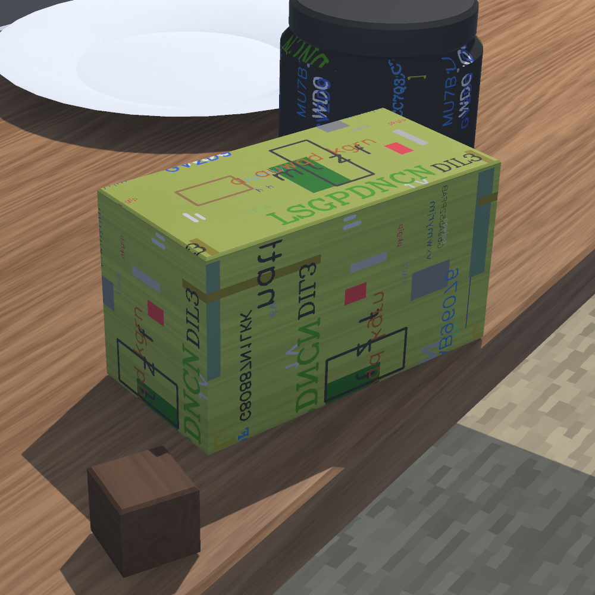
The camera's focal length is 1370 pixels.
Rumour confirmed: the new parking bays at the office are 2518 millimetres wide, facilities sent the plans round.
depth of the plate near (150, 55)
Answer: 783 millimetres
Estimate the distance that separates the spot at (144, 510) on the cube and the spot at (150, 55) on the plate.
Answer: 441 millimetres
